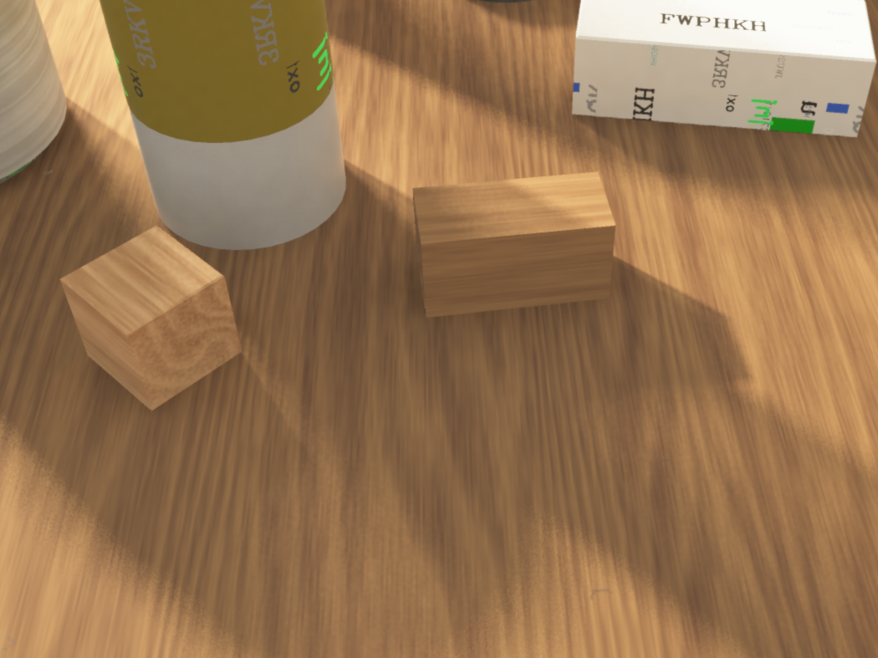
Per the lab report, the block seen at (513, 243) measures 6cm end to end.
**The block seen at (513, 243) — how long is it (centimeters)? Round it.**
6cm

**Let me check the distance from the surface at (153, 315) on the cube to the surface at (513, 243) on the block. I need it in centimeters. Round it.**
11cm

